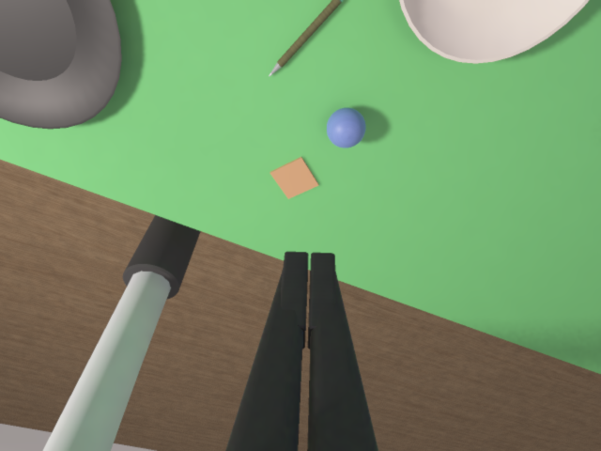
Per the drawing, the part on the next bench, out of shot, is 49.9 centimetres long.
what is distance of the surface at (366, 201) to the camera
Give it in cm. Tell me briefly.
The camera is 46.9 centimetres from the surface at (366, 201).
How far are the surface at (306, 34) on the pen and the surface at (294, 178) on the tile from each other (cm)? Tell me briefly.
They're about 16.6 centimetres apart.
